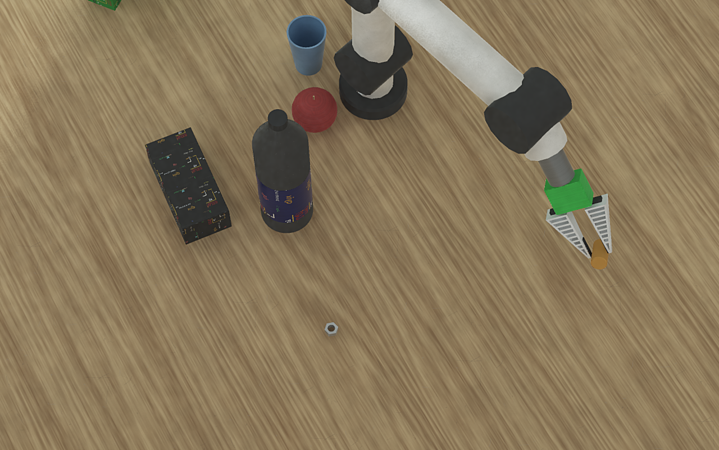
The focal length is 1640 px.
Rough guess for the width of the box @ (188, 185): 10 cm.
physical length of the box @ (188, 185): 18 cm
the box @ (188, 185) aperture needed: 9 cm
